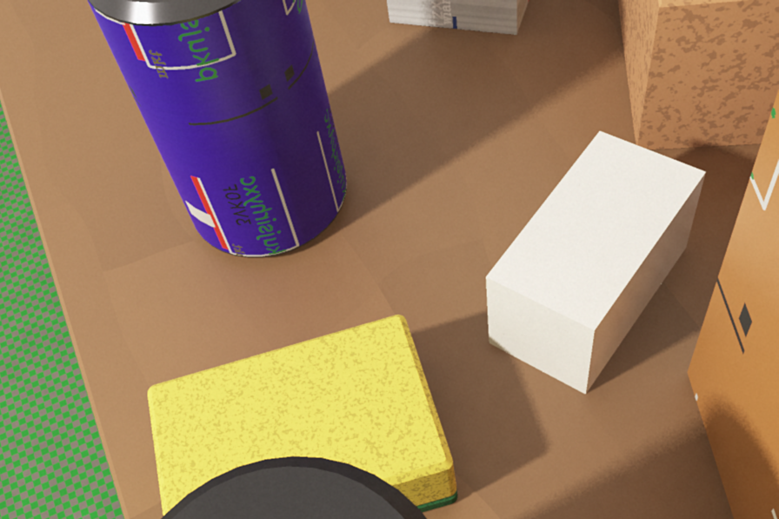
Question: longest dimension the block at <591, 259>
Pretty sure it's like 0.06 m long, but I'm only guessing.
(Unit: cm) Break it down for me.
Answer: Depth ≈ 30.8 cm
Edge pixels: (520, 358), (659, 155)
Size in the image = √((659 − 520)² + (358 − 155)²) = 246 px
Focal length ≈ 910 px
Actual size = depth × size in the image ÷ focal length = 30.8 × 246 ÷ 910 = 8.3 cm
